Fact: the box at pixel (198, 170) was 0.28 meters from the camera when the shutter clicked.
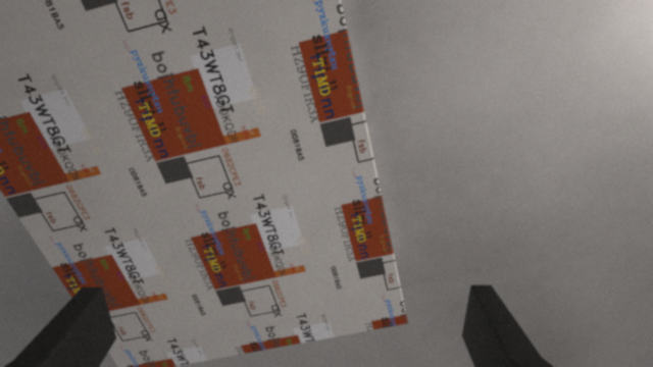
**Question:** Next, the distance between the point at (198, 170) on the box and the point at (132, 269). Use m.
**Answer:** 0.103 m

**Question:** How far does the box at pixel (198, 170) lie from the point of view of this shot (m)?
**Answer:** 0.28 m, as you mentioned.

